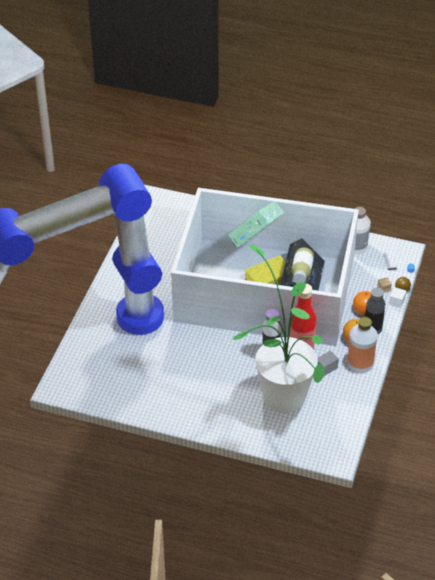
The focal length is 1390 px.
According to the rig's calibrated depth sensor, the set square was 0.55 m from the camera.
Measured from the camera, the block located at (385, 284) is 3.42 m away.
